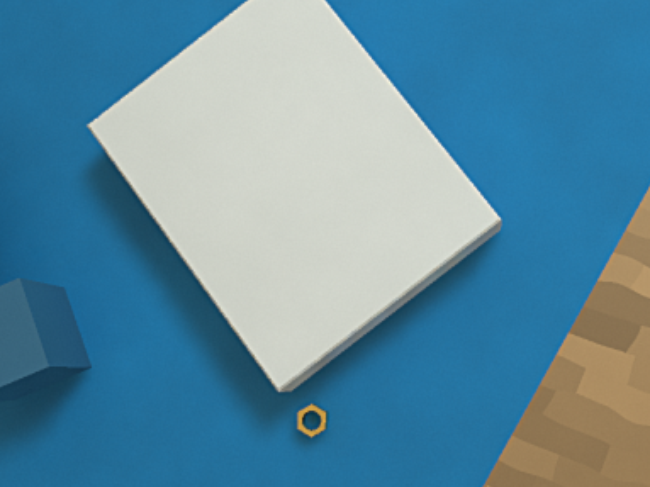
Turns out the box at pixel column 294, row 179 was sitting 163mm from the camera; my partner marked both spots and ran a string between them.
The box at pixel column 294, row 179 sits 163mm from the camera.
